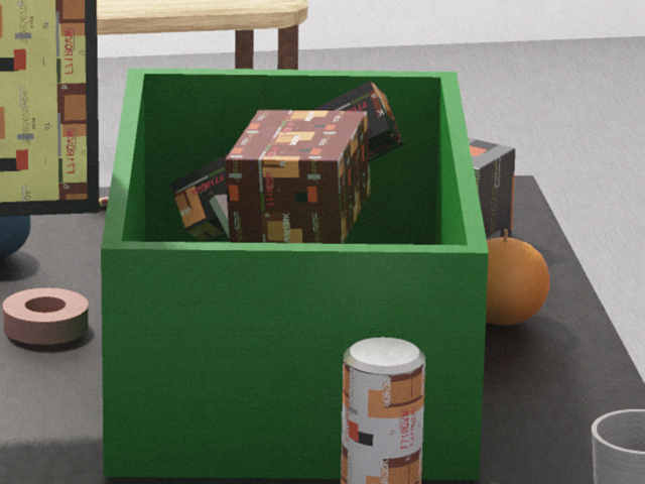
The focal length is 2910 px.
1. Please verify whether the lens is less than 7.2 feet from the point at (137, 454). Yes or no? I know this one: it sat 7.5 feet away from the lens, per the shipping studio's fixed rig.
No.
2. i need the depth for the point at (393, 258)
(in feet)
7.3 feet.
